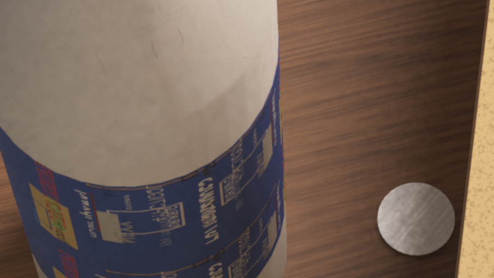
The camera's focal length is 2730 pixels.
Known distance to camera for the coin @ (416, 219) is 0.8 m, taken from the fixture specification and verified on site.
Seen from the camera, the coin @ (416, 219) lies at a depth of 0.8 m.
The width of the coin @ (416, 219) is 0.02 m.
